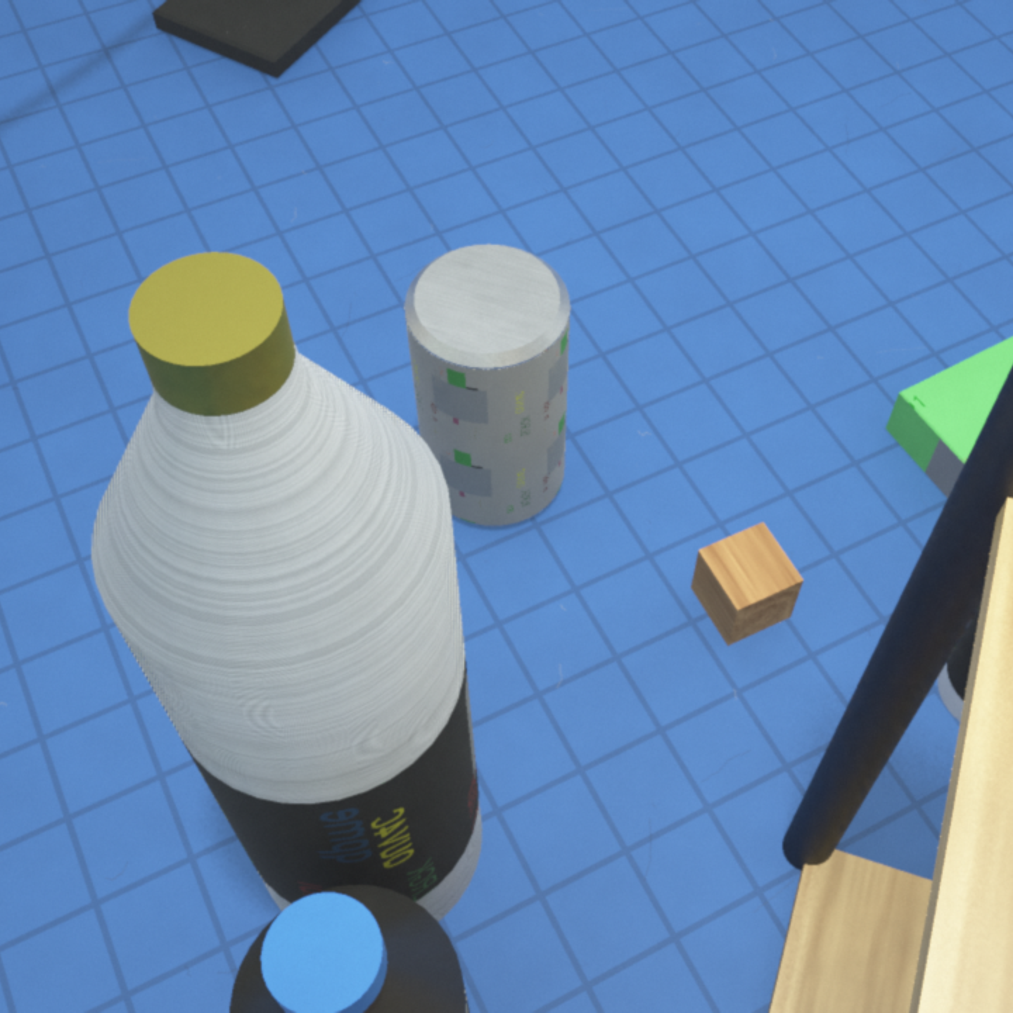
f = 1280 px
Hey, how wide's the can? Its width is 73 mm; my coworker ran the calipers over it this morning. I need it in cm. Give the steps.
Physical size = 7.3 cm (from the question)
Answer: 7.3 cm
